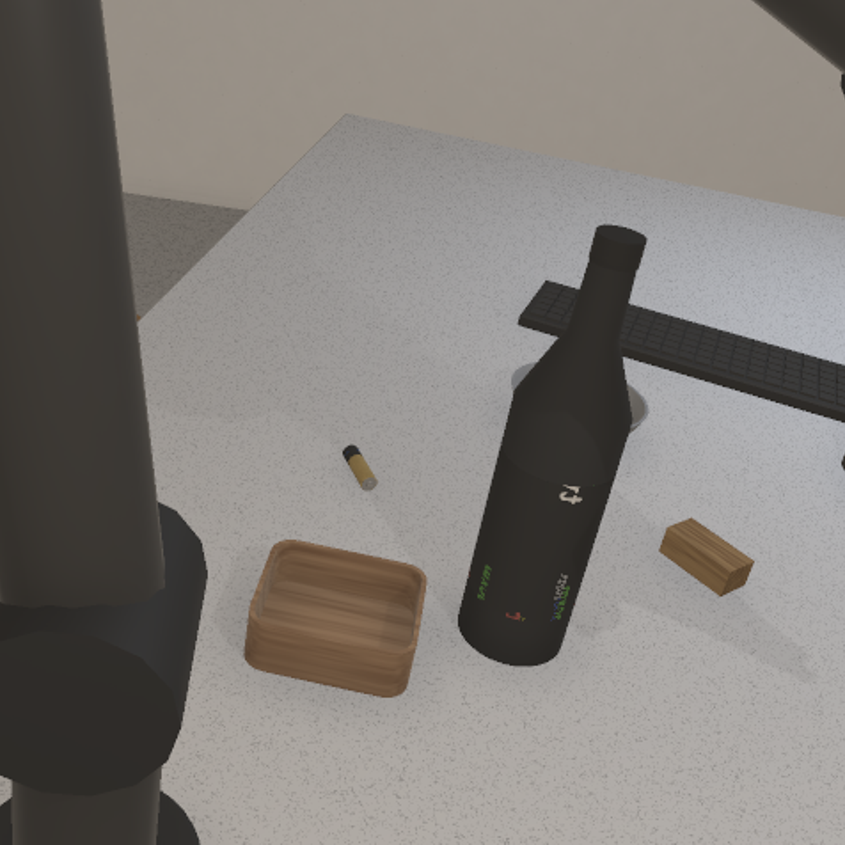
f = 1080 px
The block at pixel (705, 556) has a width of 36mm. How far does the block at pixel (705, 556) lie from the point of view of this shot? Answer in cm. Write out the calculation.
Real size = 3.6 cm (as stated)
Opposite edges: (693, 575), (718, 538)
Apparent size = sqrt((718 - 693)^2 + (575 - 538)^2) = 45 px
Distance from the camera = focal length * real size / apparent size = 1080 * 3.6 / 45 = 86.4 cm
